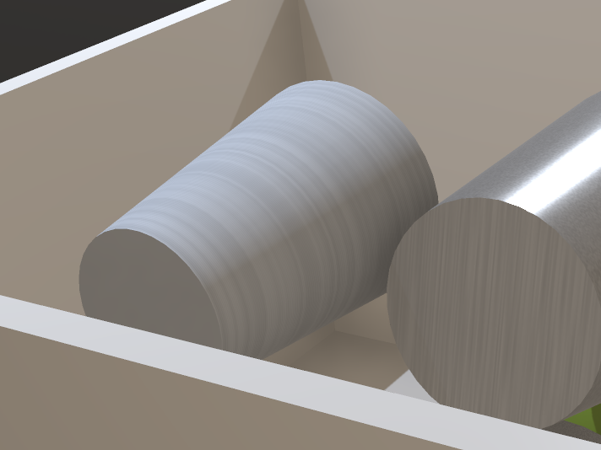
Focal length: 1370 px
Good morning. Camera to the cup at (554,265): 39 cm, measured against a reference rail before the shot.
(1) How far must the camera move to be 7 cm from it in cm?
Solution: 32 cm
